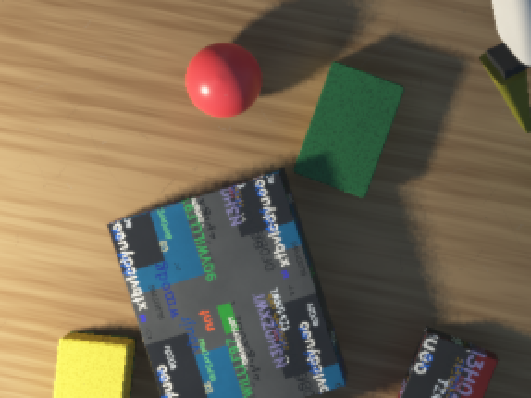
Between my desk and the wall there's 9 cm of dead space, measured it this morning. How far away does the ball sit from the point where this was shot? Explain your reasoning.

Real span: about 6.4 cm
Edges: (187, 87), (259, 72)
Apparent span = sqrt((259 - 187)^2 + (87 - 72)^2) = 74 px
Focal length: about 1210 px
Distance from the camera = focal length * real span / apparent span = 1210 * 6.4 / 74 = 104.6 cm
